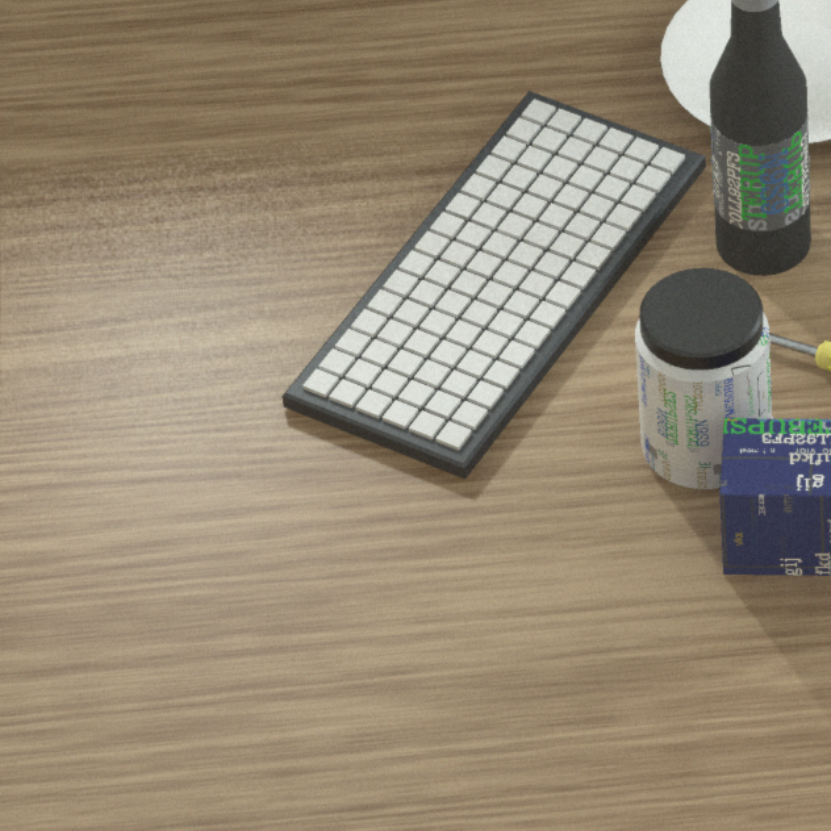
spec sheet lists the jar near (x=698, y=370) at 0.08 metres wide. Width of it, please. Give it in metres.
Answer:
0.08 metres
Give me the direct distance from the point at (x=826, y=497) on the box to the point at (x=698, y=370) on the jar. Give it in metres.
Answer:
about 0.11 metres
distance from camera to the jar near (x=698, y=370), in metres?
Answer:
about 3.62 metres
